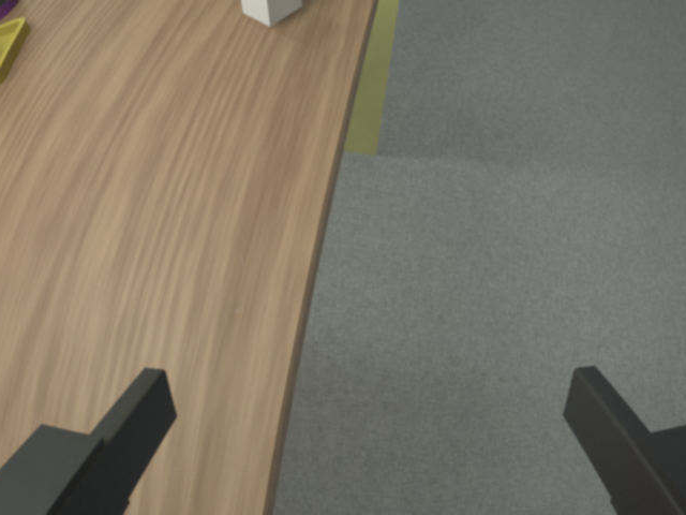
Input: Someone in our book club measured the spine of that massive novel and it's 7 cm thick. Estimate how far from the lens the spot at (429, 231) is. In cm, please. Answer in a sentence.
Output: It's 128.3 cm away.
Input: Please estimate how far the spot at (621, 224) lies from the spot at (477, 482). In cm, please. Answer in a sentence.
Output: It's about 100 cm.
